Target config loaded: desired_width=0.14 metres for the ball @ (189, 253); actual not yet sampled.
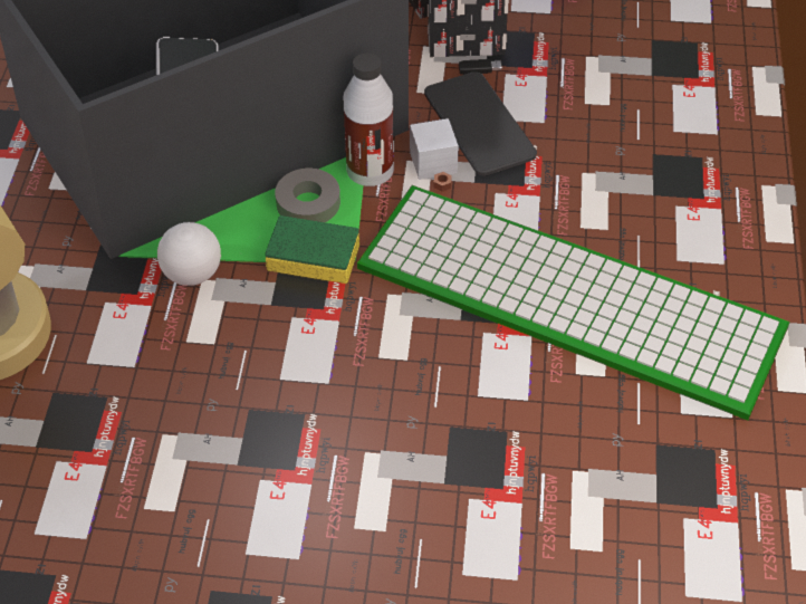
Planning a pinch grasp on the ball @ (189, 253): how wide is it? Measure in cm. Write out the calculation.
Depth ~ 159.9 cm
Opposite edges: (157, 253), (220, 253)
Apparent size = 220 - 157 = 63 px
Focal length ~ 1530 px
Physical size = depth * apparent size / focal length = 159.9 * 63 / 1530 = 6.6 cm
